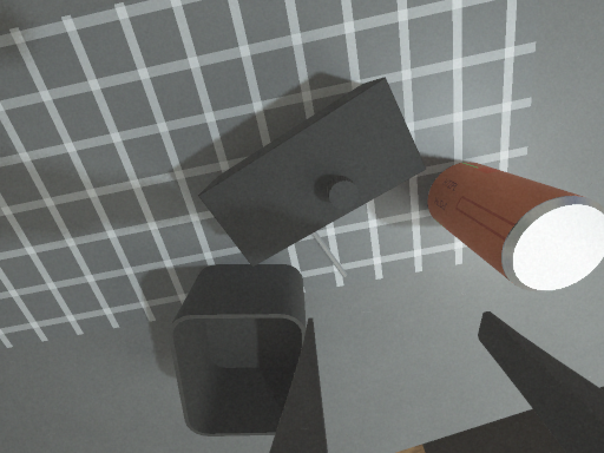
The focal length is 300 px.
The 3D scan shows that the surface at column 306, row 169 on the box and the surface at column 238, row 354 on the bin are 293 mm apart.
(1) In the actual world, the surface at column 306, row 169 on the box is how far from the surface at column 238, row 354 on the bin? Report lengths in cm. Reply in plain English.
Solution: Straight line: 29.3 cm.
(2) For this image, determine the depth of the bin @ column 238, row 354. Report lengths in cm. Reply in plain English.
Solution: The depth is 41.7 cm.
